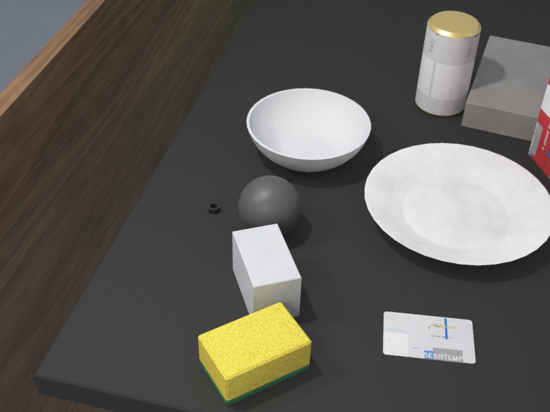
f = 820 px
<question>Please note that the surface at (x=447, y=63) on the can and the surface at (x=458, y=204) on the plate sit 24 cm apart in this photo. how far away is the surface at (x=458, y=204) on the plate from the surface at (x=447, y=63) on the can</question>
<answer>24 cm</answer>
